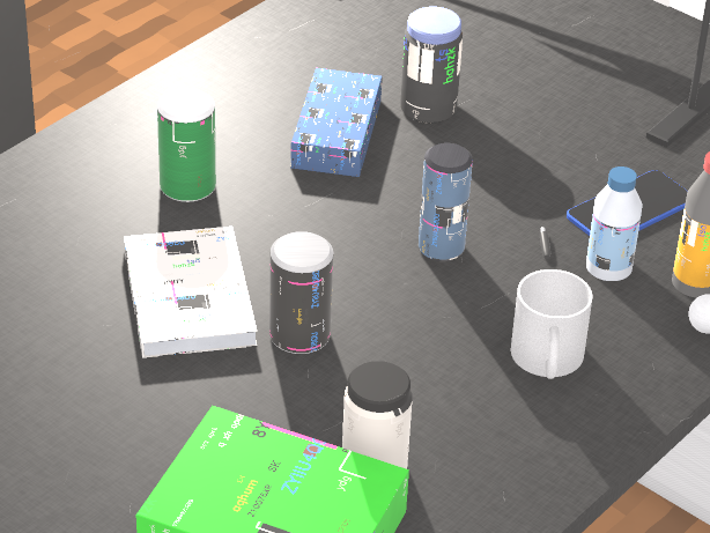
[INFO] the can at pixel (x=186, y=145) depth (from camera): 2.31 m
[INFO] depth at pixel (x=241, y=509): 1.92 m
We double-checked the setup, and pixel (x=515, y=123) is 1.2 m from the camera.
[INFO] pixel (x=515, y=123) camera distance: 1.2 m
